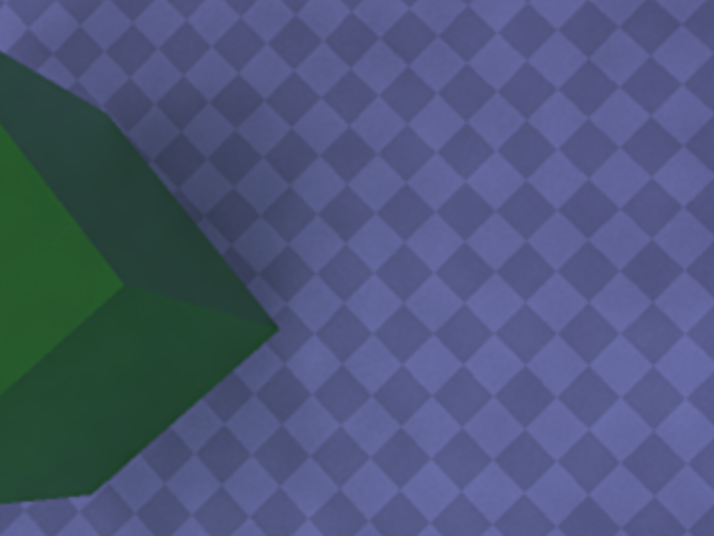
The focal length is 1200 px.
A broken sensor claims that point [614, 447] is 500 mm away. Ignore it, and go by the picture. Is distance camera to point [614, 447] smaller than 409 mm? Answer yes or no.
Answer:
yes
